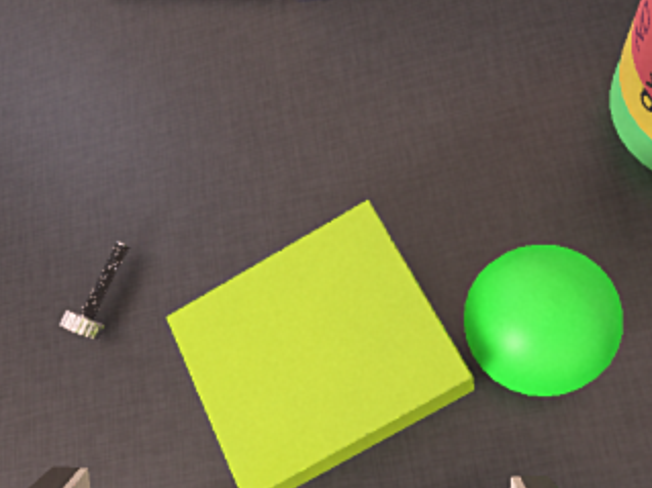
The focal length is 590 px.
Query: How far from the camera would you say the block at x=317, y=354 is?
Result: 0.16 m.
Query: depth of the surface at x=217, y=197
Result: 0.23 m.
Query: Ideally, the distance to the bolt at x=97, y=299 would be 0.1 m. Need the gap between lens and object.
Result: 0.22 m.
